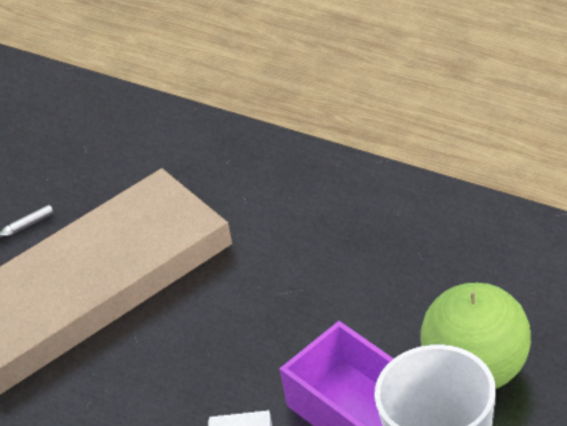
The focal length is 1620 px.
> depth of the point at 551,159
2399 millimetres
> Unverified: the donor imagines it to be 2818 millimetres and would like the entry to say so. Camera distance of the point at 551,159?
2399 millimetres
